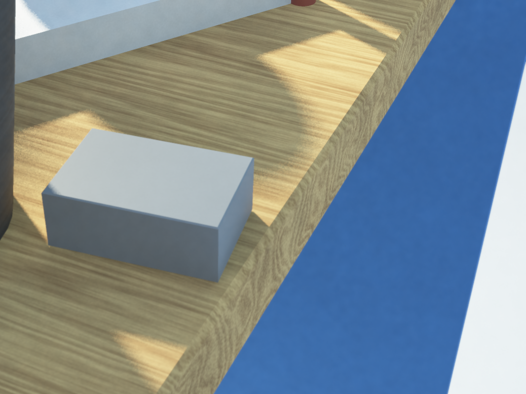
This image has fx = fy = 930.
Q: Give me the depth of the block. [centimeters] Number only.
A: 24.5
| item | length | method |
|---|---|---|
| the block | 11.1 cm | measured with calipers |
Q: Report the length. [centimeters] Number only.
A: 11.1
